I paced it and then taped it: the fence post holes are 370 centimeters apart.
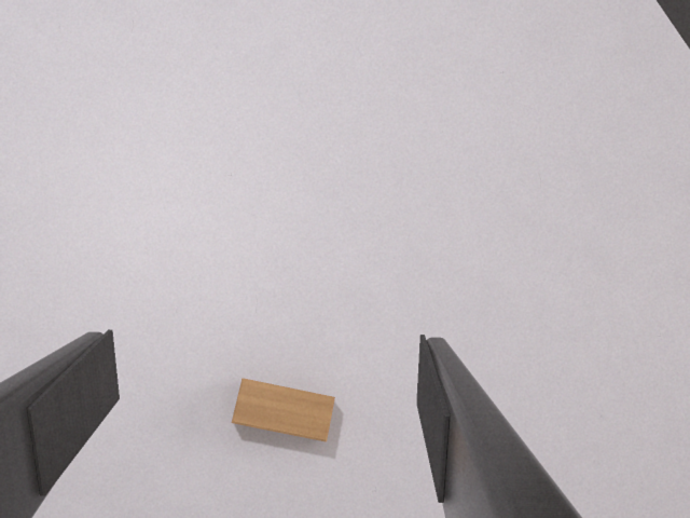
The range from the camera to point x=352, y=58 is 49 centimeters.
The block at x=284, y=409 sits 38 centimeters from the camera.
